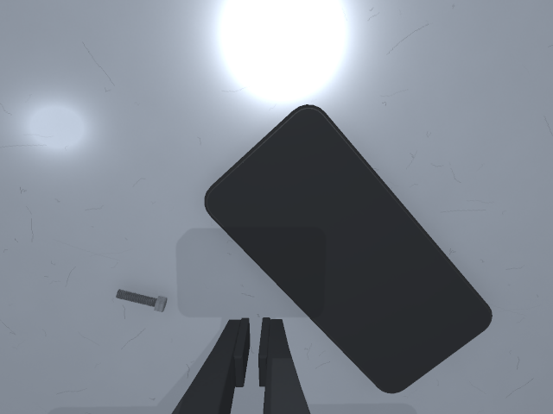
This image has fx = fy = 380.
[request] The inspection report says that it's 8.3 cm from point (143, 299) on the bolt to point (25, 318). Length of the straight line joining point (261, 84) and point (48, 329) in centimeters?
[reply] Around 21.1 cm
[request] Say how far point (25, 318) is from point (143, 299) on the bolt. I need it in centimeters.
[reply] 8.3 cm
